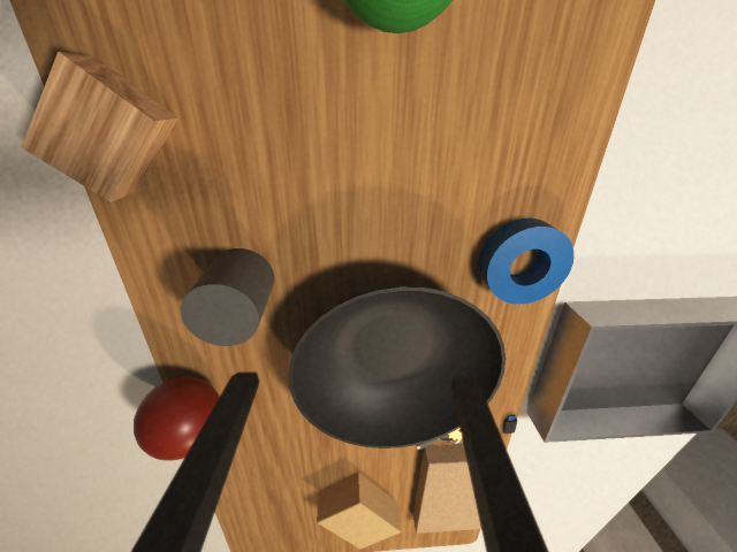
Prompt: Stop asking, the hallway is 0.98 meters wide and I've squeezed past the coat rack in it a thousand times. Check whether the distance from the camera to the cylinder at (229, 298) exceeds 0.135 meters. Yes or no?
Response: Yes.

